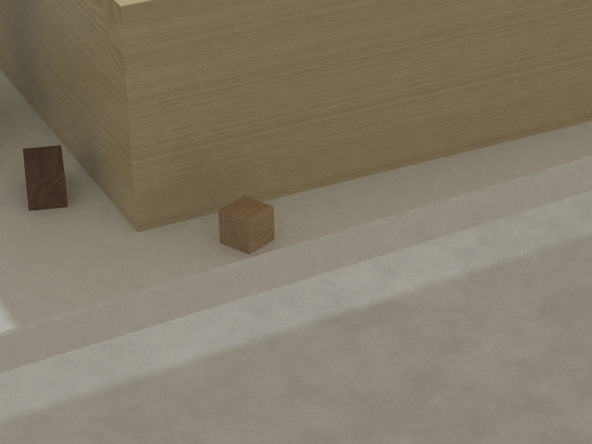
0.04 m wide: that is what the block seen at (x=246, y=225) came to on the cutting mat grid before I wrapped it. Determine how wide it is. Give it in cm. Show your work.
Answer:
Real size = 4.0 cm (as stated)
There's nothing to calculate: the width is 4.0 cm.
